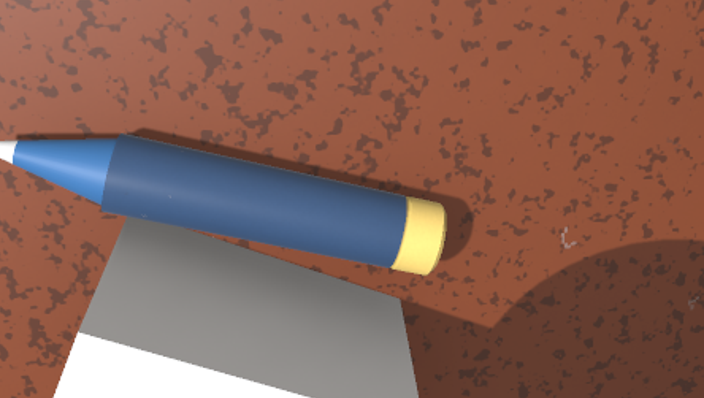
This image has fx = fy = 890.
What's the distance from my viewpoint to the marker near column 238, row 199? Maybe 185 millimeters.
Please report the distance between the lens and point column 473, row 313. About 218 millimeters from the camera.
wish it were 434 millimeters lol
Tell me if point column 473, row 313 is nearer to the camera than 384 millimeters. yes
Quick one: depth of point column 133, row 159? Roughly 183 millimeters from the viewpoint.
